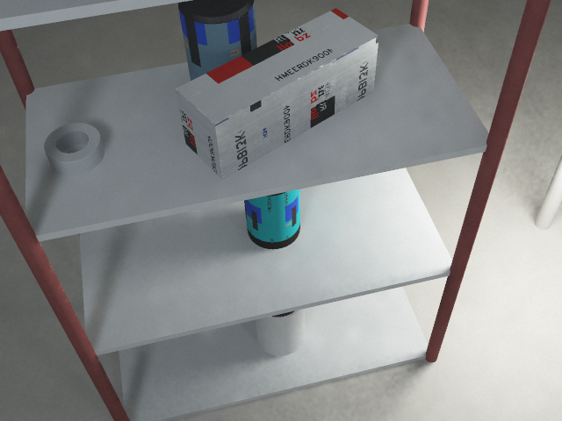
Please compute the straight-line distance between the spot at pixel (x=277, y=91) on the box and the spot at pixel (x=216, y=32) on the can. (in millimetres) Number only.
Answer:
86
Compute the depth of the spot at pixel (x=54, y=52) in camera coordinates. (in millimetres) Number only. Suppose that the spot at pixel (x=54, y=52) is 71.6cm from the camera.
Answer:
716
